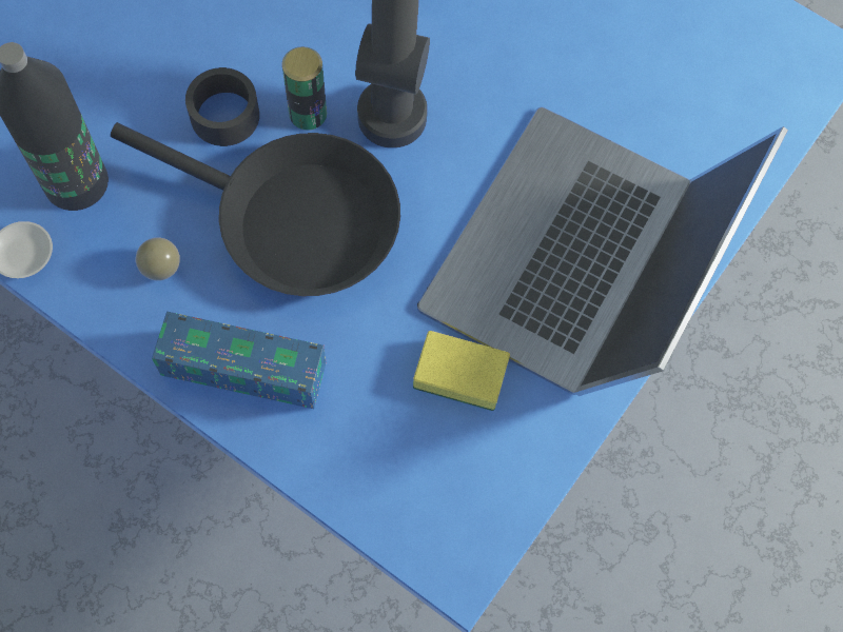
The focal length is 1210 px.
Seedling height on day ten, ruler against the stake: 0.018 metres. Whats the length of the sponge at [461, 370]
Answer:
0.11 metres
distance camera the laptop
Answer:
1.63 metres
